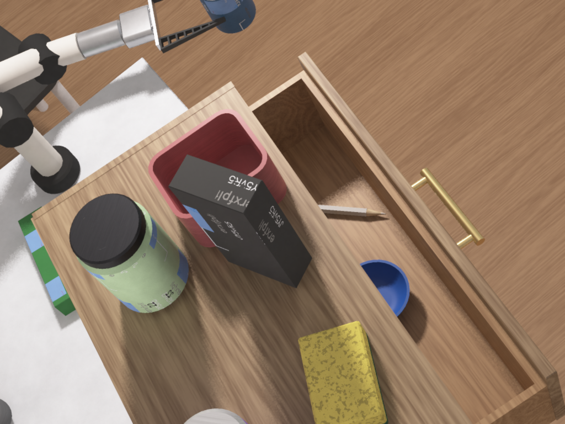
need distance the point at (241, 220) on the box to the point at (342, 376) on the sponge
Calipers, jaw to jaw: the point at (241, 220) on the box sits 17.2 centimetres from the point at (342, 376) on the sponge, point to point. 17.2 centimetres.
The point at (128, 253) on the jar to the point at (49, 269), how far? 70.1 centimetres.
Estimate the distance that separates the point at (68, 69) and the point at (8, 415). 158.6 centimetres.
